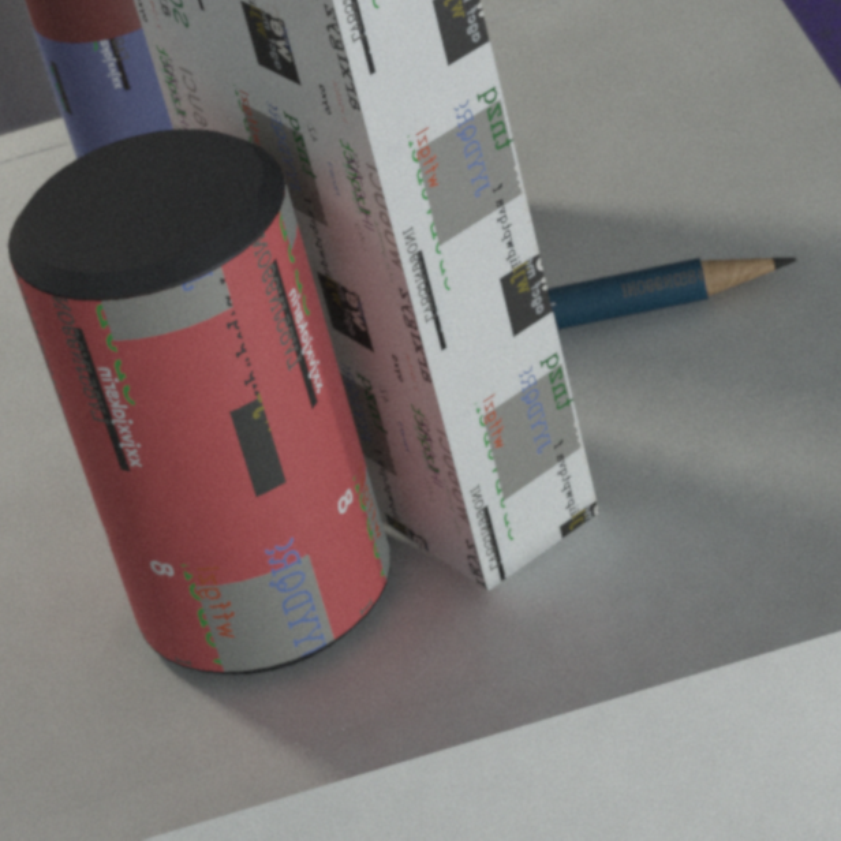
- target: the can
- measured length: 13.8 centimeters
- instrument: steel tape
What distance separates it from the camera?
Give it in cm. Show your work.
Physical span = 13.8 cm, as given
Opposite edges: (120, 140), (295, 663)
Span in the image = sqrt((295 - 120)^2 + (663 - 140)^2) = 552 px
Focal length ≈ 2950 px
Distance from the camera = focal length * physical span / span in the image = 2950 * 13.8 / 552 = 73.8 cm
